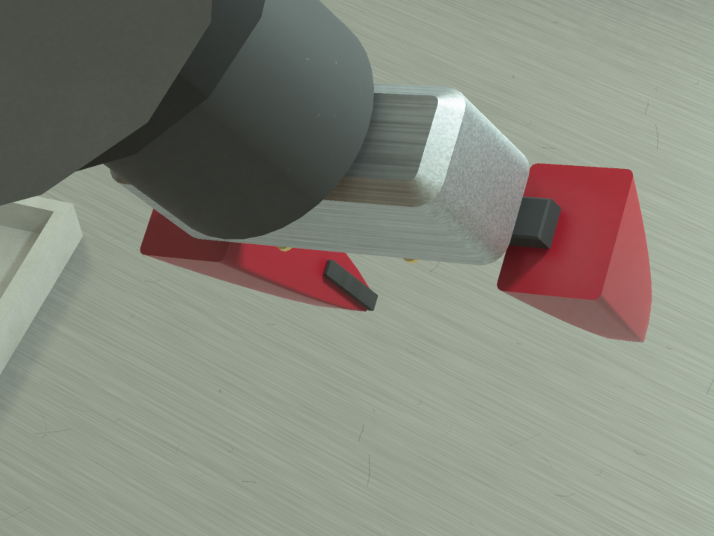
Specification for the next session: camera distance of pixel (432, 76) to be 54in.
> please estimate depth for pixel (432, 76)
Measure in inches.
Depth: 41in.
